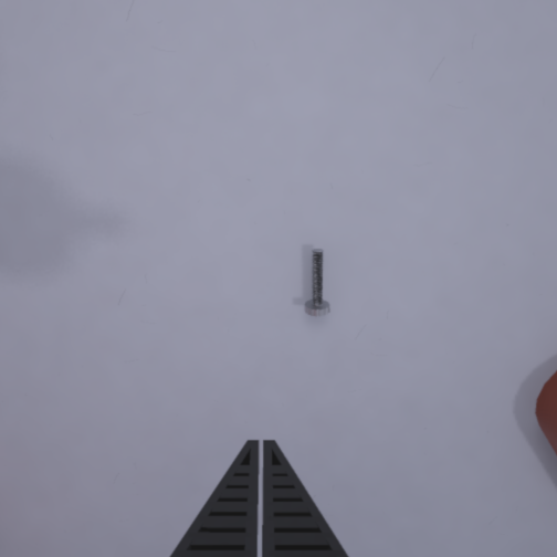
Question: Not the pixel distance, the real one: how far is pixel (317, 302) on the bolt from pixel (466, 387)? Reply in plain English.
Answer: The segment joining pixel (317, 302) on the bolt and pixel (466, 387) has a length of 16.1 cm.

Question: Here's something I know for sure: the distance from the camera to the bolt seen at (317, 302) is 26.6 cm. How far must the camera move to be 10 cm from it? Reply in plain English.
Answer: It works out to 16.6 cm.

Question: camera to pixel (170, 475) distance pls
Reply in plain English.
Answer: The range from the camera to pixel (170, 475) is 33.9 cm.

